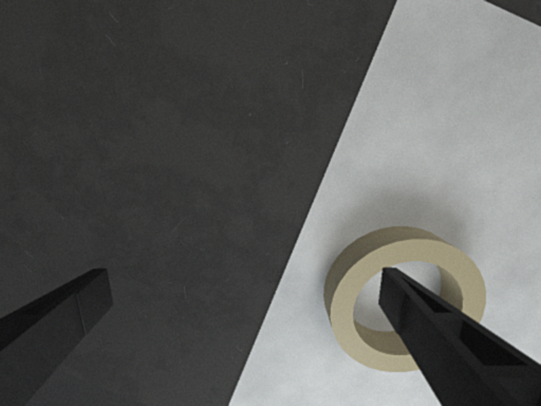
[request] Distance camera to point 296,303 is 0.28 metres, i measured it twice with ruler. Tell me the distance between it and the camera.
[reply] The answer is 0.28 metres.
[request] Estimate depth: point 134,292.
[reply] The depth is 0.276 metres.
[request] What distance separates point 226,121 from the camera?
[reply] Depth: 0.232 metres.
